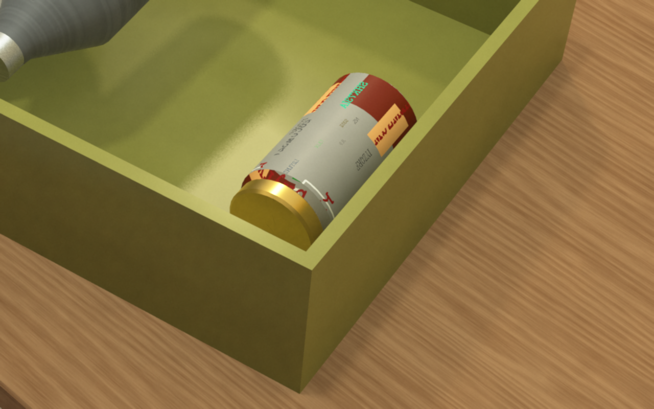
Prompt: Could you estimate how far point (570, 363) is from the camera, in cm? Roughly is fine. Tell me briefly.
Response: Point (570, 363) is at a depth of 101 cm.

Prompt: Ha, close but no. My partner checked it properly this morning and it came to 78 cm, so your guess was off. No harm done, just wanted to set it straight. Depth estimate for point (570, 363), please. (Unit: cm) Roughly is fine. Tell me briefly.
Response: The range from the camera to point (570, 363) is 78 cm.

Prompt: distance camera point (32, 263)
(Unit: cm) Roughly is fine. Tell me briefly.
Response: Point (32, 263) has a depth from the camera of 80 cm.

